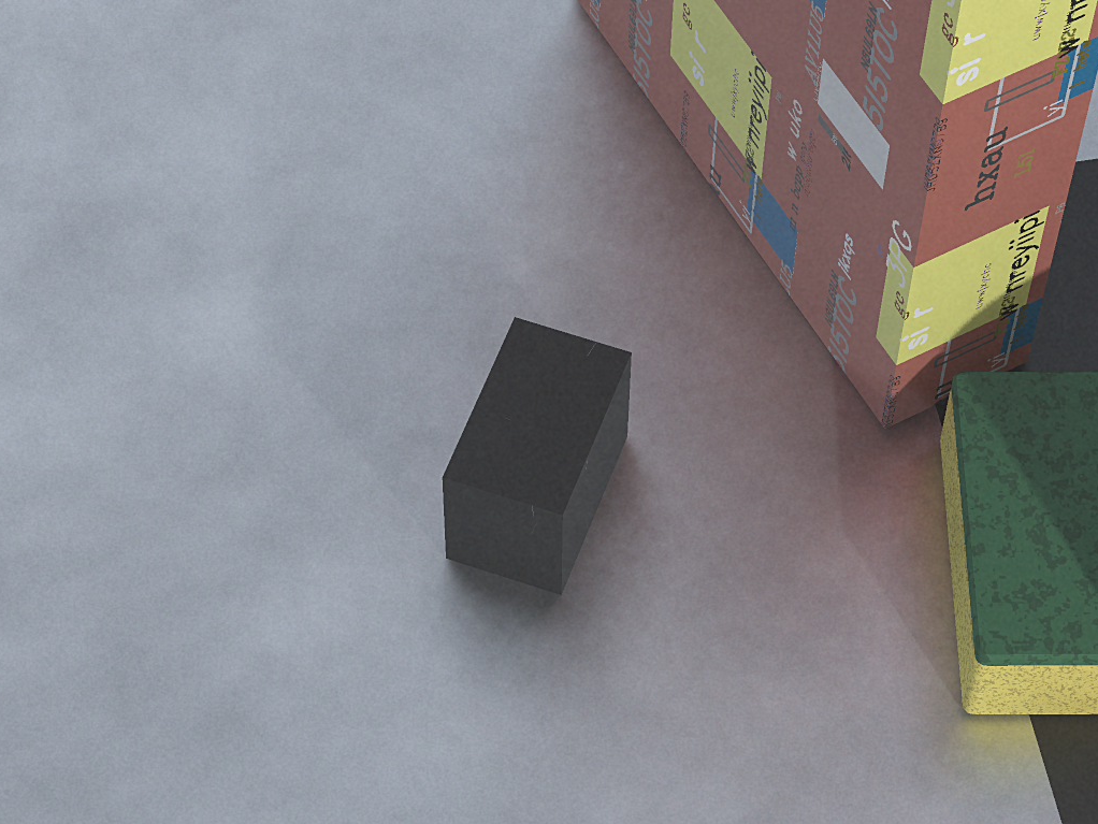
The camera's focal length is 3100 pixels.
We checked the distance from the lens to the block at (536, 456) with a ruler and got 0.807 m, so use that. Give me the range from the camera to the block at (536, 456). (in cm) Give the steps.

Depth ≈ 80.7 cm (given)
Answer: 80.7 cm
